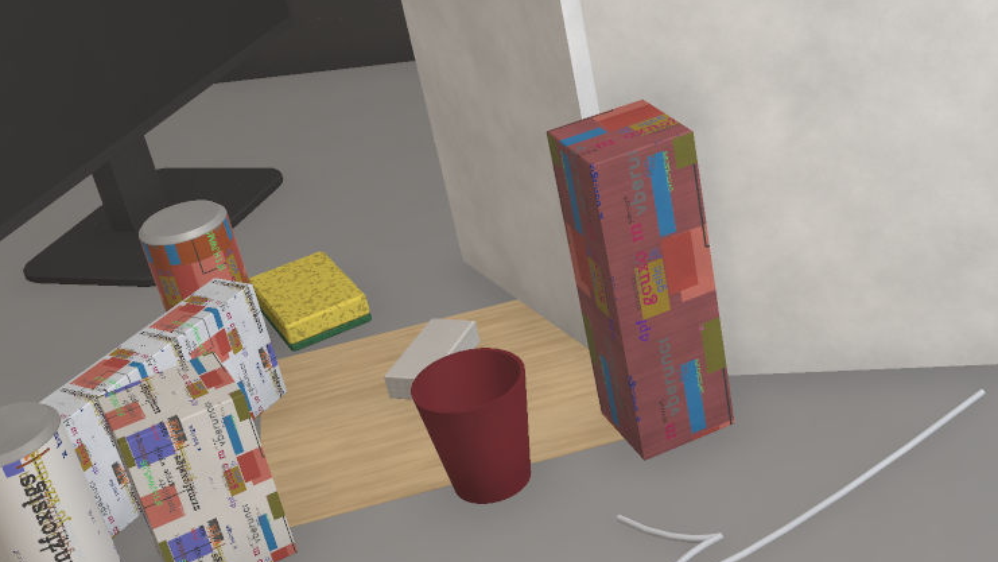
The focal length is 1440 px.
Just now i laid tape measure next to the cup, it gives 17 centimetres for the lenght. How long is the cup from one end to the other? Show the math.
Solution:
Actual span: about 17.0 cm (from the question)
Answer: 17.0 cm
